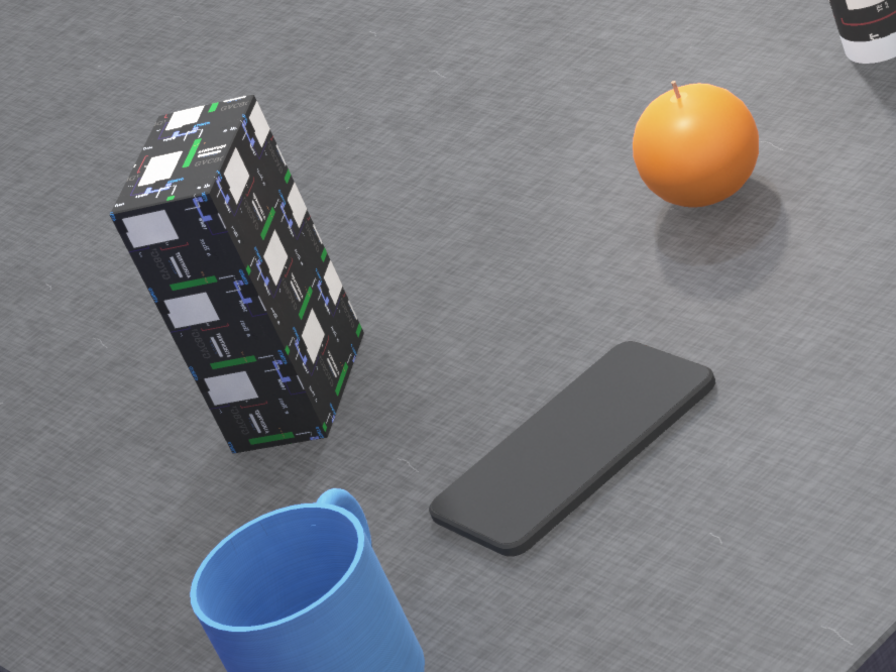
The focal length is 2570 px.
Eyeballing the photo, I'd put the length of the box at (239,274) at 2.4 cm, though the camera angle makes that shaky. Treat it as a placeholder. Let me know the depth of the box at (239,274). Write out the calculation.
Physical size ≈ 19.5 cm
Opposite edges: (163, 115), (313, 439)
Apparent size = sqrt((313 - 163)^2 + (439 - 115)^2) = 357 px
Depth = focal length * physical size / apparent size = 2570 * 19.5 / 357 = 140.4 cm
